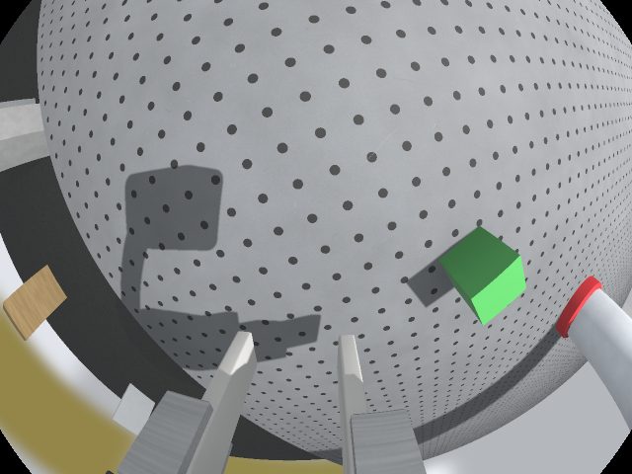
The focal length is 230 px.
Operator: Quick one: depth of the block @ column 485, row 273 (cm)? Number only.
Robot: 8.7
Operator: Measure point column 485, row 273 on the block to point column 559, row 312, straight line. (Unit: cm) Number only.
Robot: 23.6
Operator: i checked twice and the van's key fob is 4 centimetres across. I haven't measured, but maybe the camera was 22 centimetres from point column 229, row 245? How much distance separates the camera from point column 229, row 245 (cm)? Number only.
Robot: 11.4
